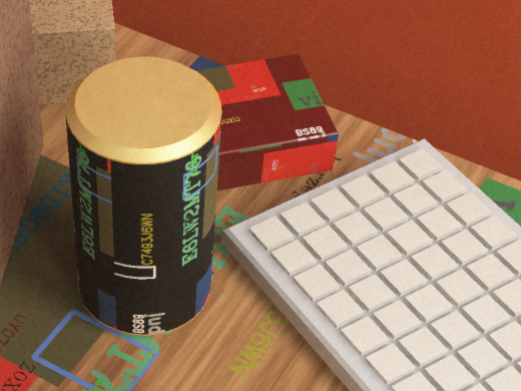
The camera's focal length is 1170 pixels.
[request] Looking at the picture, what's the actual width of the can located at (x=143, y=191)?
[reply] 6.3cm
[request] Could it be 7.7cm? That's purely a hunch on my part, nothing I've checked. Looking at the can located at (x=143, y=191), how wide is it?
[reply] 6.3cm
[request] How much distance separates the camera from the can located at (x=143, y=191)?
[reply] 48.7cm
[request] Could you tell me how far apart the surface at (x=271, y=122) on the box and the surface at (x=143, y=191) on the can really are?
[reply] 15.9cm
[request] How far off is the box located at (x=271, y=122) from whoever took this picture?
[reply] 62cm
